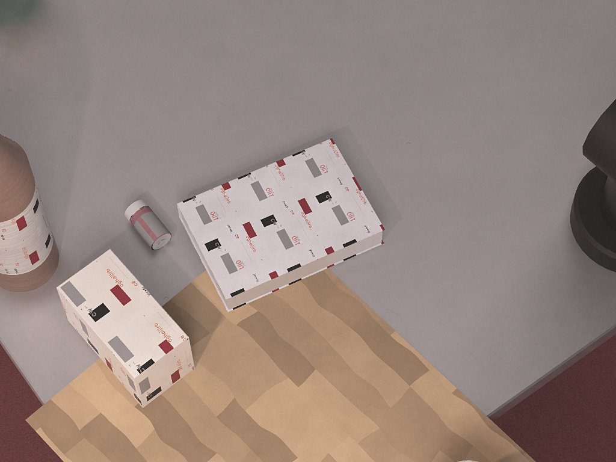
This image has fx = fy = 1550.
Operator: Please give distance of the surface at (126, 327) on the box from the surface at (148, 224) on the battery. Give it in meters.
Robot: 0.15 m.
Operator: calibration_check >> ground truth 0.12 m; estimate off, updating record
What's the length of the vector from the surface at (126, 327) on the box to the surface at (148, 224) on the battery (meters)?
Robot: 0.12 m.
